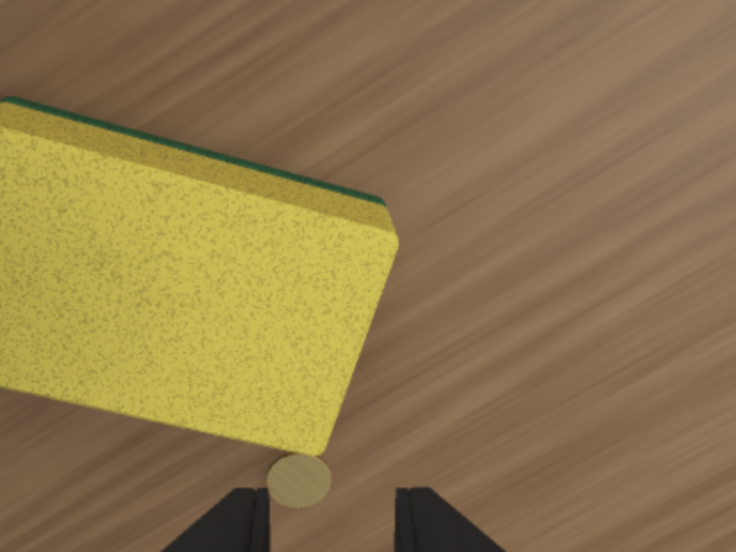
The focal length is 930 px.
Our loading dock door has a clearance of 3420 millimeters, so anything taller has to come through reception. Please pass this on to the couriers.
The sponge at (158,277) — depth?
234 millimeters or so.
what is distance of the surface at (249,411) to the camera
Depth: 253 millimeters.
